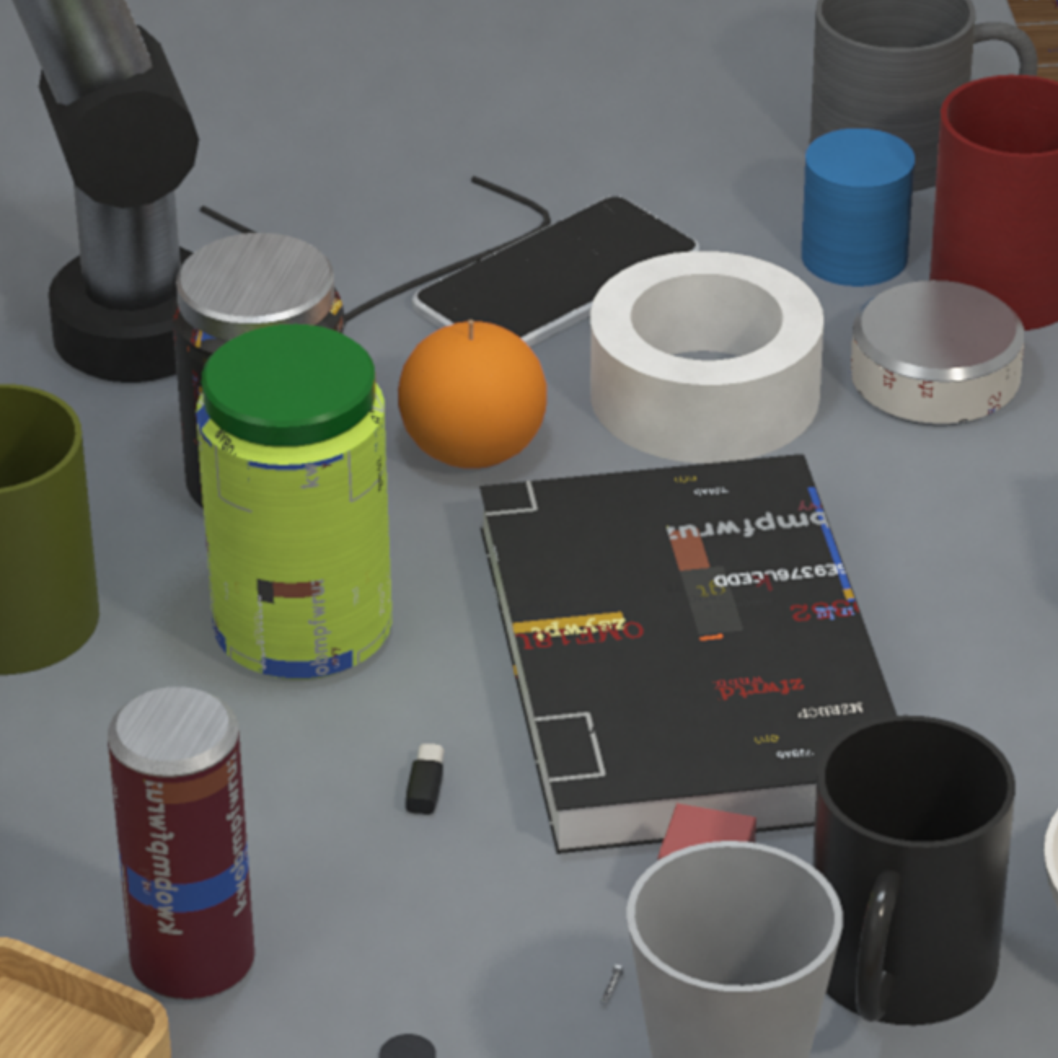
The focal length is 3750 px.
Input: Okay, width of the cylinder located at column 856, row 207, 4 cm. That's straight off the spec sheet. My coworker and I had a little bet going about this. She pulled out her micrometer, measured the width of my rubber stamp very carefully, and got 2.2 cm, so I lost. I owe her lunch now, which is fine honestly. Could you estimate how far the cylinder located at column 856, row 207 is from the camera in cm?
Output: 142 cm
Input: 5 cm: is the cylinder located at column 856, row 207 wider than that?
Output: No
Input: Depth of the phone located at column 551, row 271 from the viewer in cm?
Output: 145 cm
